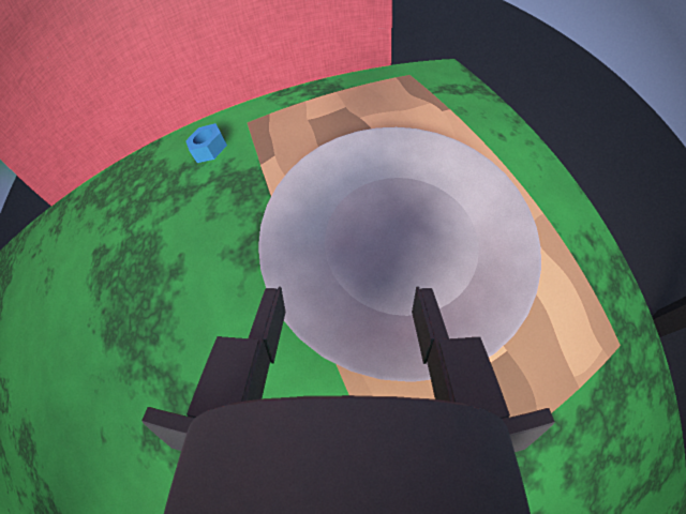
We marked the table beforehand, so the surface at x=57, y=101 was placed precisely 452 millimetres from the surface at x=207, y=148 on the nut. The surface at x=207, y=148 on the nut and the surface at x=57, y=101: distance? 452 millimetres
